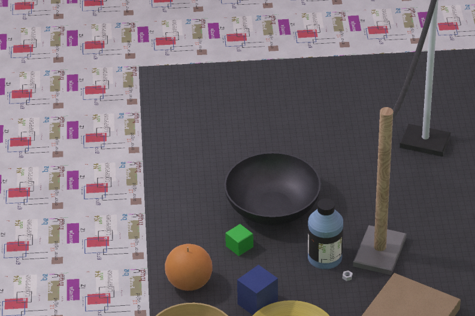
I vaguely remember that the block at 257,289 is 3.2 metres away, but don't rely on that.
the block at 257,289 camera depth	3.3 metres
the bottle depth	3.3 metres
